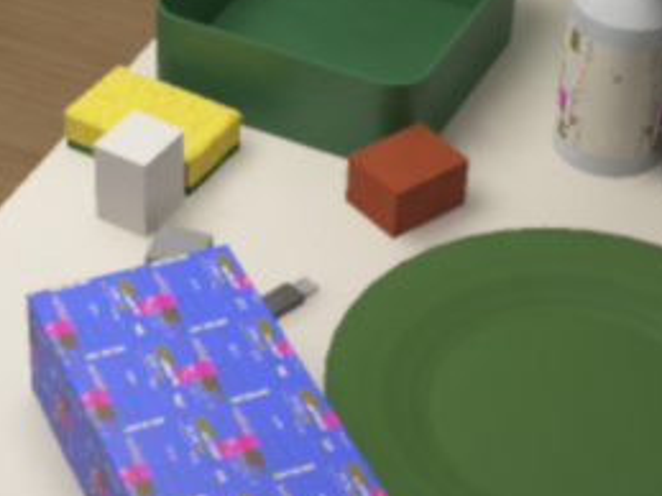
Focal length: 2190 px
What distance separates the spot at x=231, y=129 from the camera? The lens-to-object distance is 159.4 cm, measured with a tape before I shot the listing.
159.4 cm
